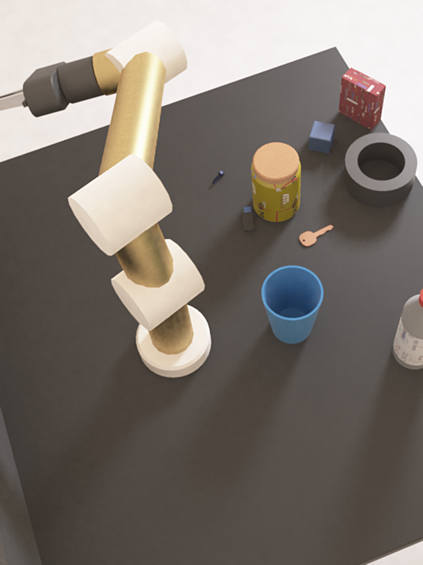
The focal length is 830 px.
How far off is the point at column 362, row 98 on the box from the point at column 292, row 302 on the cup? 37.6 centimetres
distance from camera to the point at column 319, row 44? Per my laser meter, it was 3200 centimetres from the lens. 3200 centimetres can't be right. It looks like about 254.9 centimetres.
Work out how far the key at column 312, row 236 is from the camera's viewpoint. 132.4 centimetres
